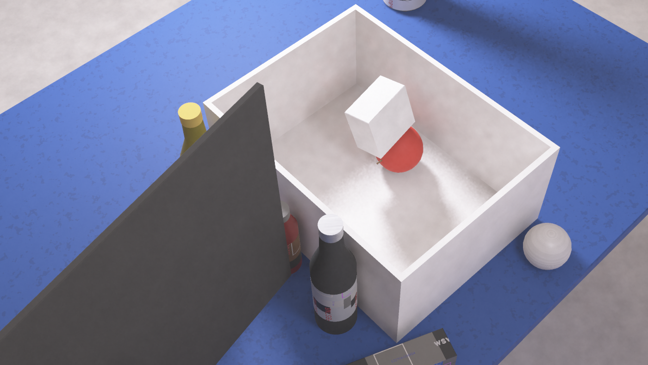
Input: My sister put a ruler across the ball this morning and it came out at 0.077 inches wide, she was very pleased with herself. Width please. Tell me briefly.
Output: I think there's been a mix-up: it looks like 2.6 inches, not 0.077 inches.
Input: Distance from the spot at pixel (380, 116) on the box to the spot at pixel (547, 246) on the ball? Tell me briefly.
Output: Around 11.6 inches, point to point.
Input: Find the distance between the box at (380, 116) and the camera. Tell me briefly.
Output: Maybe 44.4 inches.
